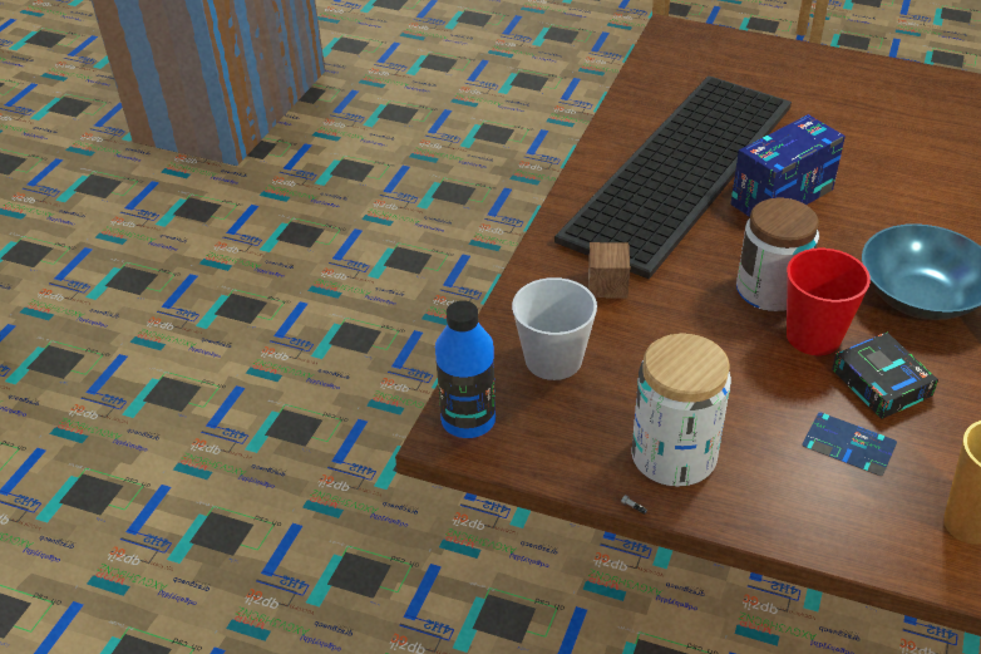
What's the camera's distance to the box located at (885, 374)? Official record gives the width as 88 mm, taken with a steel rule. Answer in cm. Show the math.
Physical size = 8.8 cm (from the question)
Endpoints: (856, 345), (913, 403)
Size in pixels = √((913 - 856)² + (403 - 345)²) = 81 px
Focal length ≈ 1150 px
Depth = focal length · physical size / size in pixels = 1150 · 8.8 / 81 = 124.9 cm
